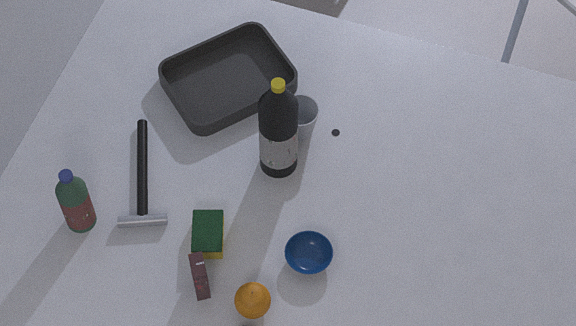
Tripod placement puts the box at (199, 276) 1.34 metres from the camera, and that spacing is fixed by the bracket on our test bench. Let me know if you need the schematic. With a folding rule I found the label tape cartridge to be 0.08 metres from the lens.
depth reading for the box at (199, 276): 1.34 metres.
